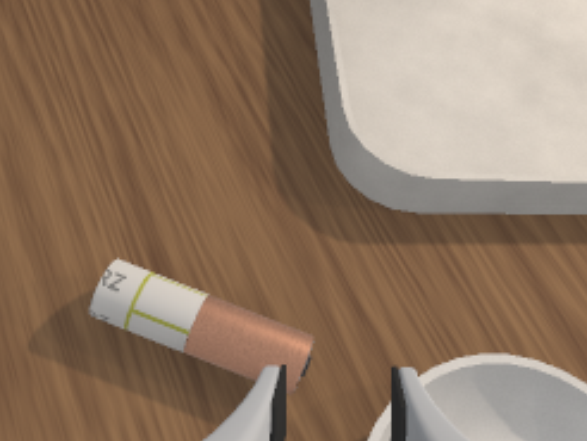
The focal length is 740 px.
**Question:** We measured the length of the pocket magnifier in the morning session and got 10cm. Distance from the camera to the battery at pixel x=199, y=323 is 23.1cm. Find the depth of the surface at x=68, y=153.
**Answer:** 27.6cm

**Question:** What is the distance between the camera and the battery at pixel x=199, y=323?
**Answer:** 23.1cm

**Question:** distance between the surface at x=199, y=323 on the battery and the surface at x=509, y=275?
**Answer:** 12.2cm

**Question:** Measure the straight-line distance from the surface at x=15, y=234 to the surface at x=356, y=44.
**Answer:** 16.3cm

